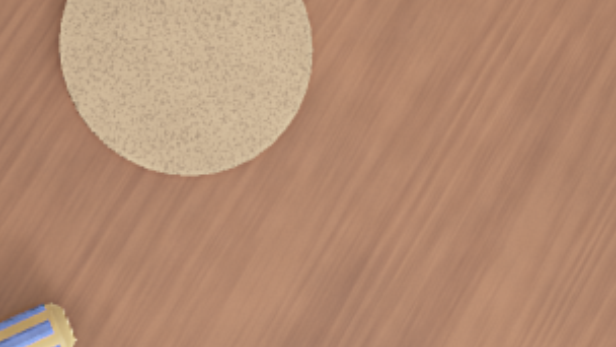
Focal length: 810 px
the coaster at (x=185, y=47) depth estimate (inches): 11.3
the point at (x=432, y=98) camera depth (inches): 12.7
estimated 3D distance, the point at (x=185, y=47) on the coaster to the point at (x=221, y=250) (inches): 3
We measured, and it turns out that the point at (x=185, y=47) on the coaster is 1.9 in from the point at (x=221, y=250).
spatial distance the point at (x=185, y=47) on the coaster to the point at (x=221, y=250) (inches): 1.9
